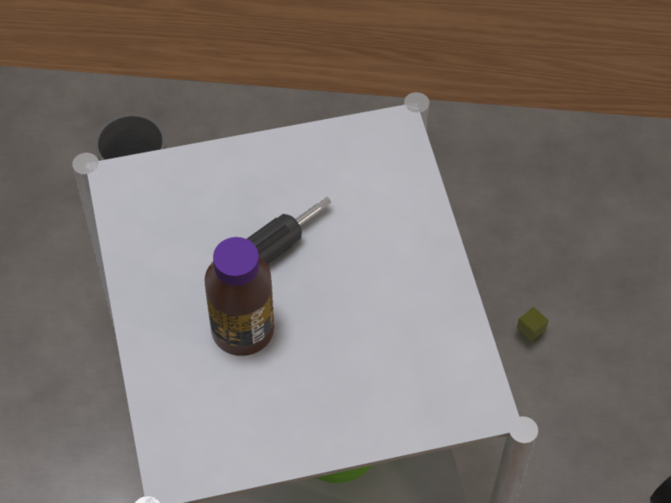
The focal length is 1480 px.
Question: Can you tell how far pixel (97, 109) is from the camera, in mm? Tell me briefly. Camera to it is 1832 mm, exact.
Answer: 1832 mm, going by the figure you gave.

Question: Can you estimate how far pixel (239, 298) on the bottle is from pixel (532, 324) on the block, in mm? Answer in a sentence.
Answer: It comes to 547 mm.

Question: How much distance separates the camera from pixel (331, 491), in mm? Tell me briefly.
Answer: Depth: 1565 mm.

